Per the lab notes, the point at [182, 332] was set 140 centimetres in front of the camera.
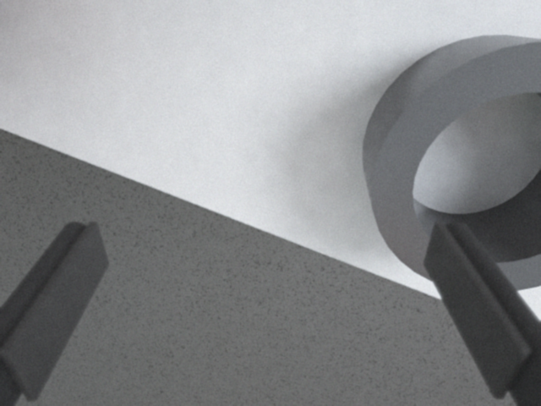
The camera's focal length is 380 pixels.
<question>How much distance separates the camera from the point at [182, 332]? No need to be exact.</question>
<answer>140 centimetres</answer>
